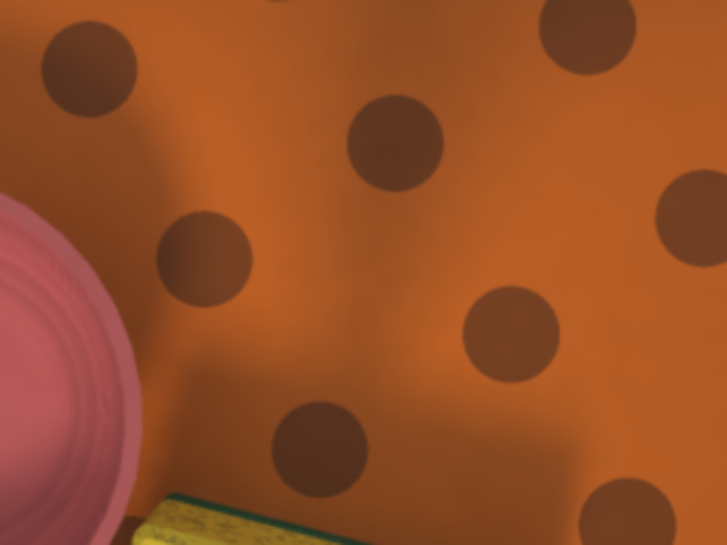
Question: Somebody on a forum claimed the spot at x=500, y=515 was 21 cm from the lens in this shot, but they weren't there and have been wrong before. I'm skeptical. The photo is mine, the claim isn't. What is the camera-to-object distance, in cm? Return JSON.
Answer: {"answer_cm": 18.1}

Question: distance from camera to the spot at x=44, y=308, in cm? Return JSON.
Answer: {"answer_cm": 16.9}

